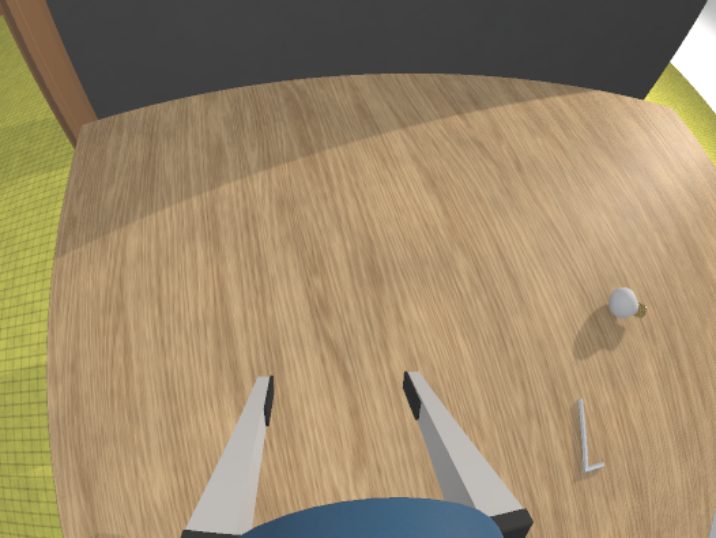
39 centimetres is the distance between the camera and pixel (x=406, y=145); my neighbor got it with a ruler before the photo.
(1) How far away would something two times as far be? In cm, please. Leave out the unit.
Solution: 78
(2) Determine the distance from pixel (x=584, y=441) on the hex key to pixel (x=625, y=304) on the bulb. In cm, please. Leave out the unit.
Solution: 14
